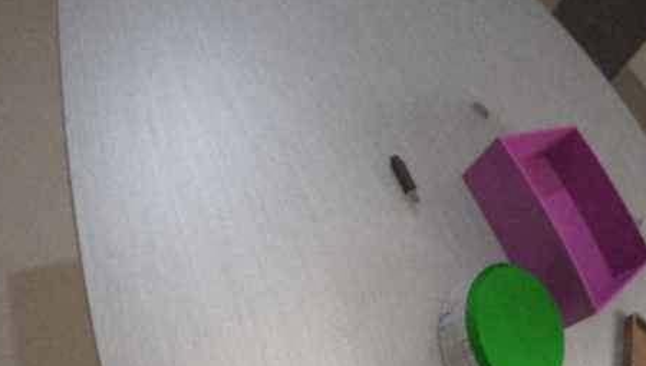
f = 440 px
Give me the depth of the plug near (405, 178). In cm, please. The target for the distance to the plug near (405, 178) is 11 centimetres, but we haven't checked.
I'd say 30 centimetres.

